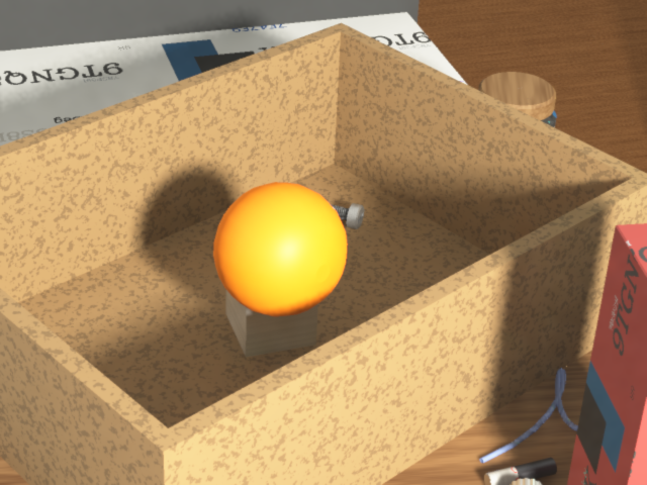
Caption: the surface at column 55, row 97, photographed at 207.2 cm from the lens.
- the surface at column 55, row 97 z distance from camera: 207.2 cm
